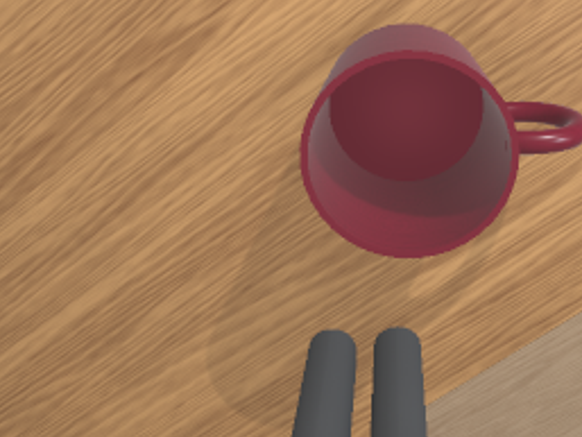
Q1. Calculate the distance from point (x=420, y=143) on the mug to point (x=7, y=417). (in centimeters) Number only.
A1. 30.3

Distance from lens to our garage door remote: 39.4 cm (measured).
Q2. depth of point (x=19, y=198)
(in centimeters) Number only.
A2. 35.7

